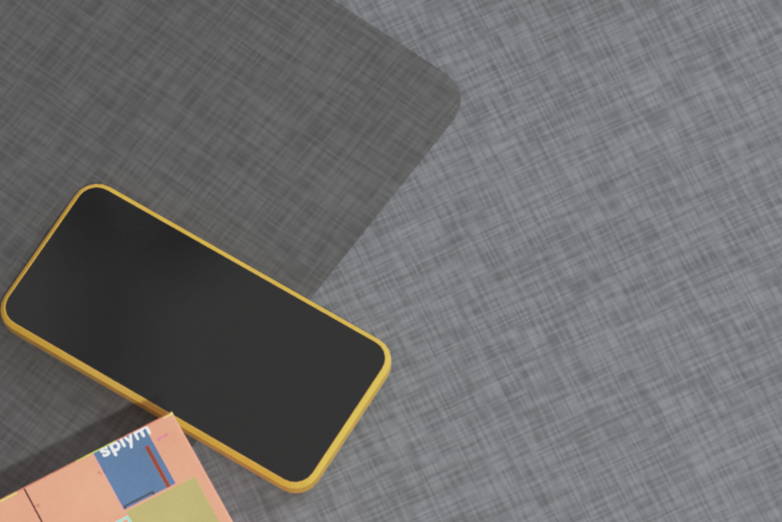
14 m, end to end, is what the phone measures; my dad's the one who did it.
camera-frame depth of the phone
Roughly 165 centimetres
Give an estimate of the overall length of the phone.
It looks closer to 14 centimetres, so I'd double-check that 14 m.
